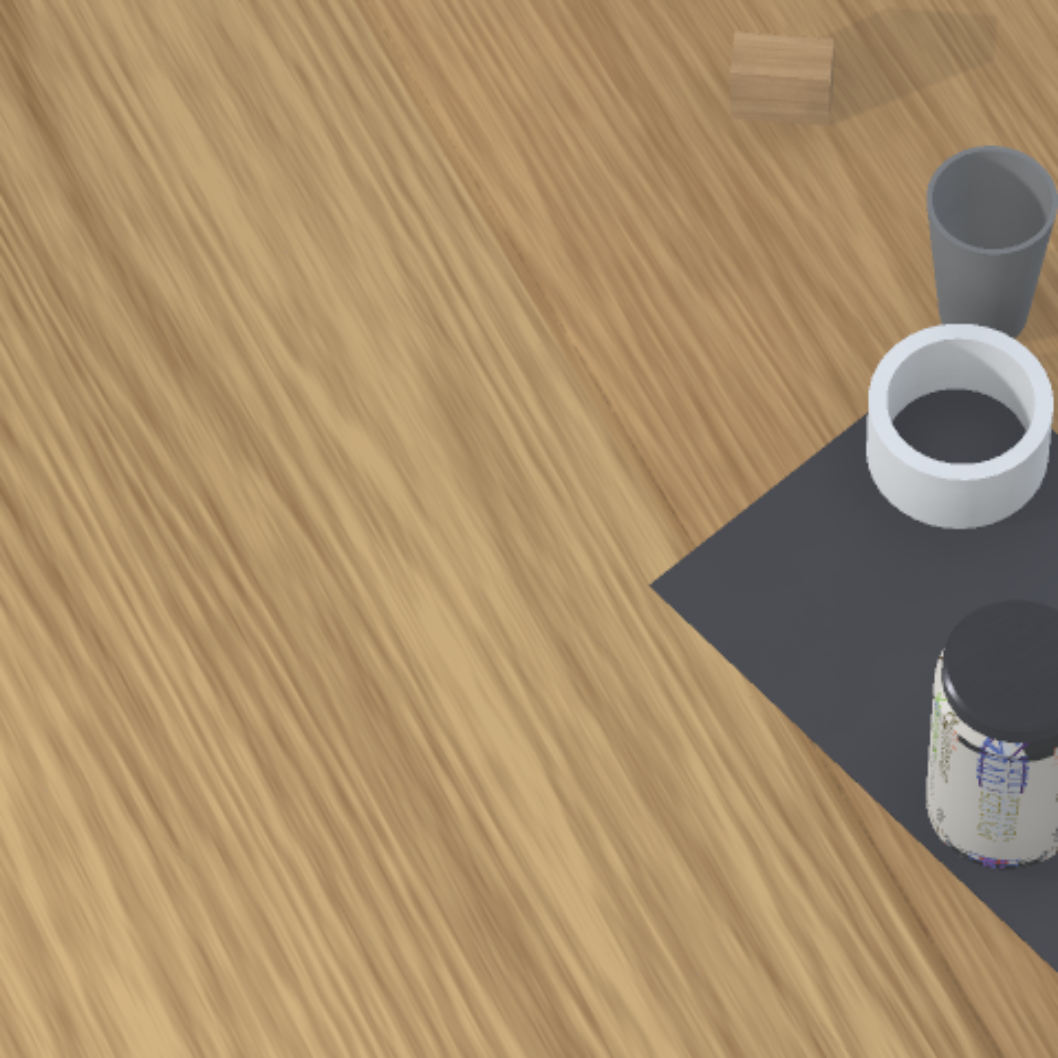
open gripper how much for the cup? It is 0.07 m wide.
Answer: 0.07 m wide.
